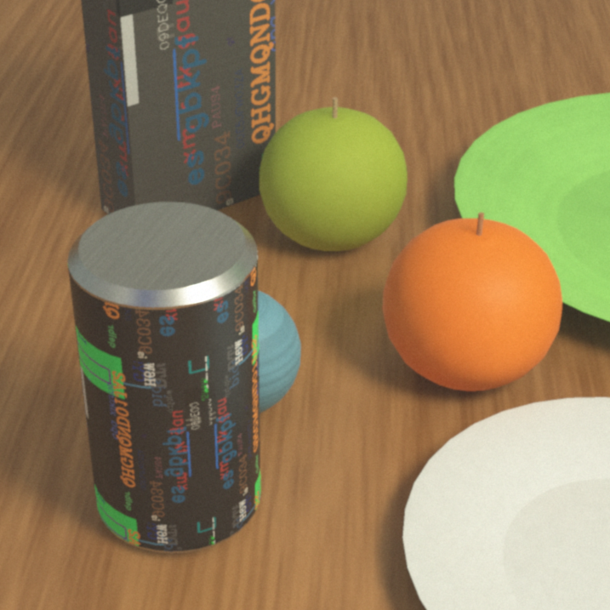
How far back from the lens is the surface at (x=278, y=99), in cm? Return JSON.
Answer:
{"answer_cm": 81}
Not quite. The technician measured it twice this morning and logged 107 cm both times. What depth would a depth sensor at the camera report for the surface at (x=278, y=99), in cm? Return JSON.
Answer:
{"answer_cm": 107}
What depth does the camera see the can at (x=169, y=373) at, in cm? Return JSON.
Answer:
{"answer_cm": 55}
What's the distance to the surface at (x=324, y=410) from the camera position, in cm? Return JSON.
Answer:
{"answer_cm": 72}
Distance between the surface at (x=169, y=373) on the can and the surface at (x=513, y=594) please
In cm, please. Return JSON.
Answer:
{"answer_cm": 20}
